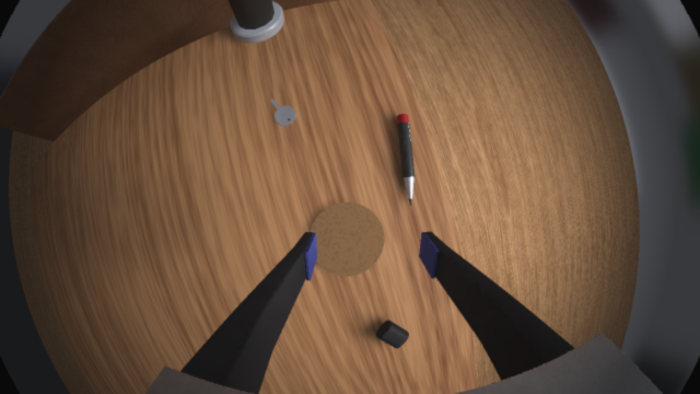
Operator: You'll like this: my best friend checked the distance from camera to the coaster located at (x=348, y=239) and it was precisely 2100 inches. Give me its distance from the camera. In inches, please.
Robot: I think there's been a mix-up: it looks like 12 inches, not 2100 inches.
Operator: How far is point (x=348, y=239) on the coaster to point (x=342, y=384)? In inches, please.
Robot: 10 inches
